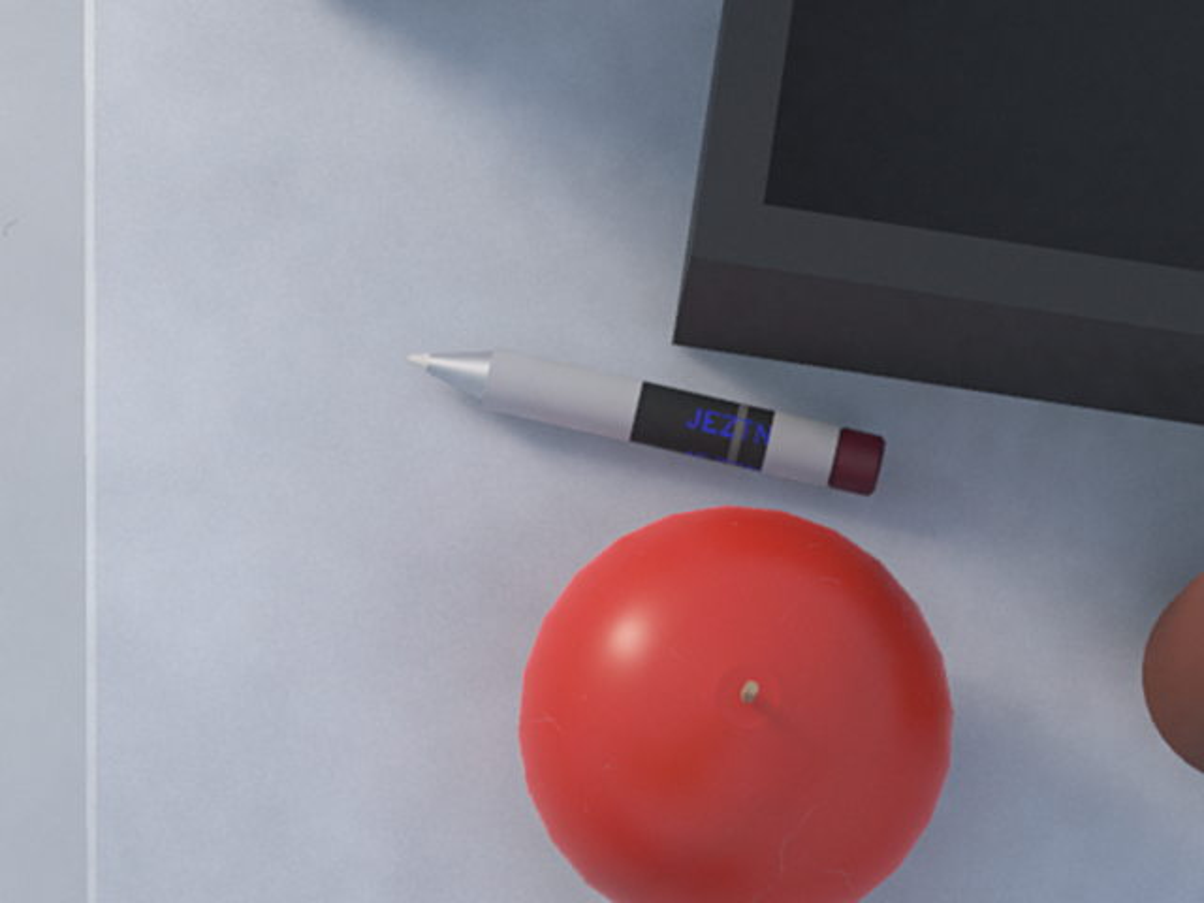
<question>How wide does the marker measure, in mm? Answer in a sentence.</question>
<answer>Edge to edge, the marker spans 12 millimetres.</answer>
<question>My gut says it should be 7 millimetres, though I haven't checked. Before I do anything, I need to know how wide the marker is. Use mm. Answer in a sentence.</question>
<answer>The width across the marker works out to 12 millimetres.</answer>
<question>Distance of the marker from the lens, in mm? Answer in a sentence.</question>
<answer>The range from the camera to the marker is 834 millimetres.</answer>
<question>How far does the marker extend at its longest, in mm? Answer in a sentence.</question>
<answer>The longest visible dimension of the marker is 96 millimetres.</answer>
